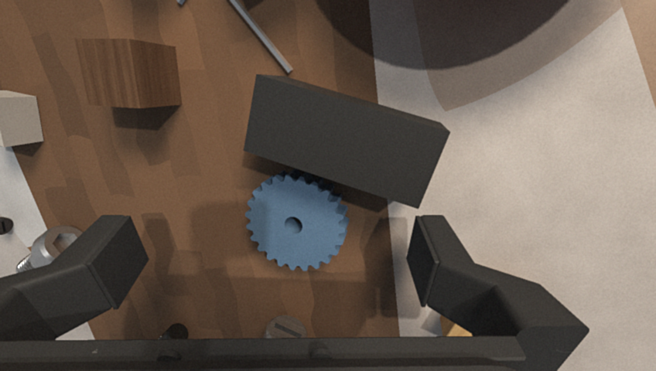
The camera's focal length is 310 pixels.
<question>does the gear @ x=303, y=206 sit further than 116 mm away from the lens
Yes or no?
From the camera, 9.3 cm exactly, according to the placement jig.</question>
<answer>no</answer>
